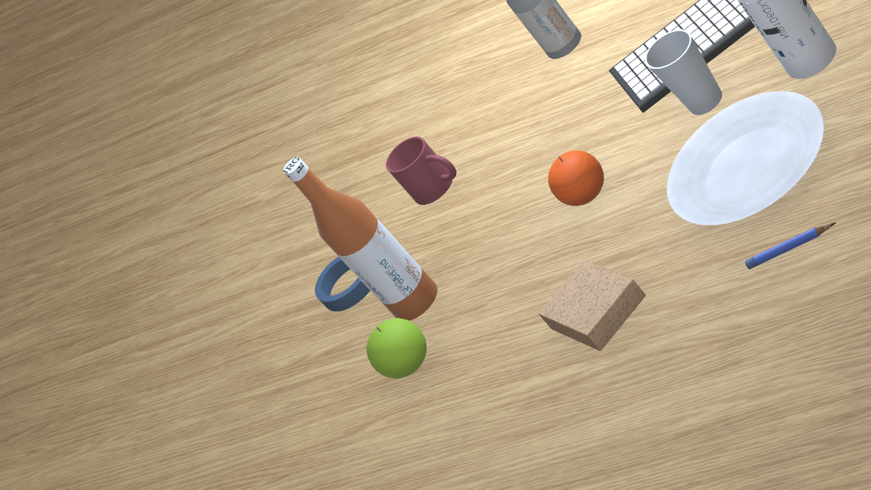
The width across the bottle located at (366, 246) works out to 0.07 metres.
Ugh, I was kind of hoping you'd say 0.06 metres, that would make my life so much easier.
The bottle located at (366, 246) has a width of 0.07 metres.
